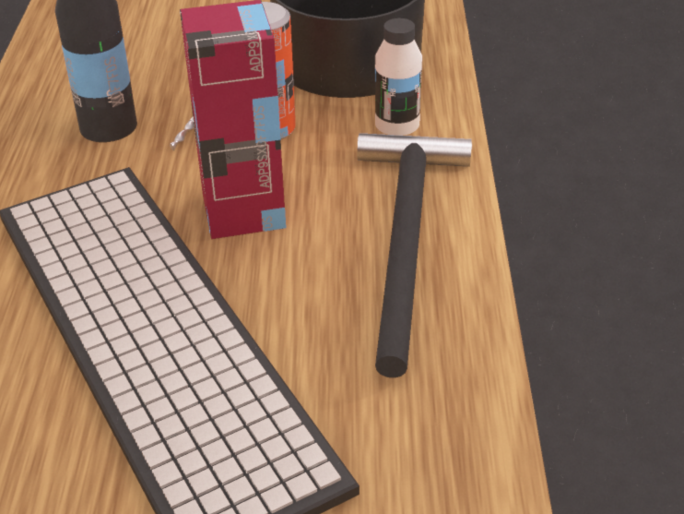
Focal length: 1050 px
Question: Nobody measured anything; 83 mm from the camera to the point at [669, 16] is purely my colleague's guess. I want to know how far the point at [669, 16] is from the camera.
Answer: 2785 mm

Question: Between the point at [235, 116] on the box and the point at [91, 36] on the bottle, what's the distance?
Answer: 212 mm

